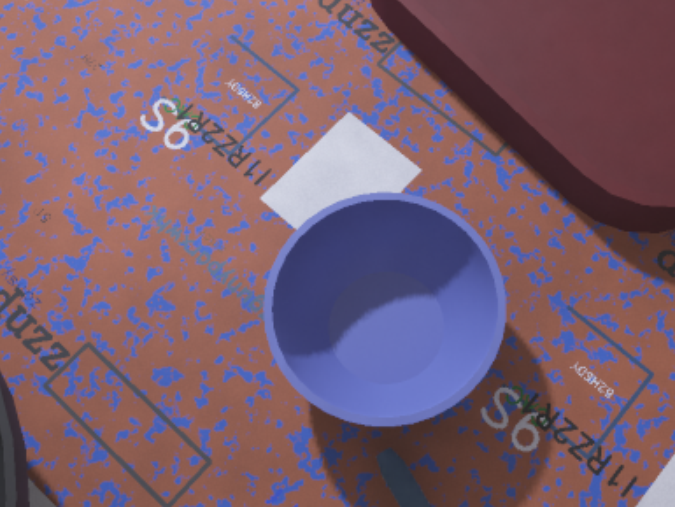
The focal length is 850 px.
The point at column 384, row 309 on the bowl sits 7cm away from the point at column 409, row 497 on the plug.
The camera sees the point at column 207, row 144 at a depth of 35.8cm.
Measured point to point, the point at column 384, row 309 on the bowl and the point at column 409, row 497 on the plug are 7cm apart.
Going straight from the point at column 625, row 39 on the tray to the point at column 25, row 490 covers 28.9cm.
